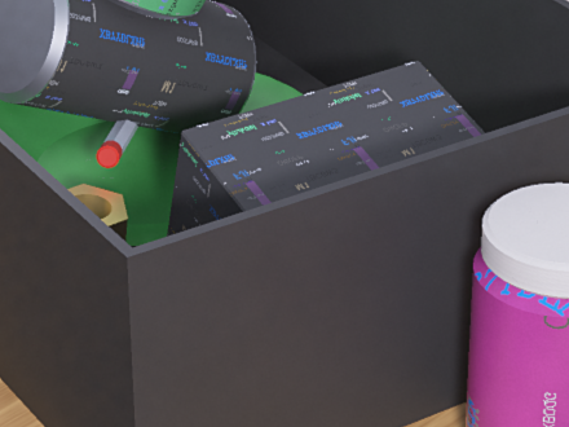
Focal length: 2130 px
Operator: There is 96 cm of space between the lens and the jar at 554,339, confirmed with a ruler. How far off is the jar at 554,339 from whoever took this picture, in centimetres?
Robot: 96 cm
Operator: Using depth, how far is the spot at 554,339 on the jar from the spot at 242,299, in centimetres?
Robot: 14.2 cm
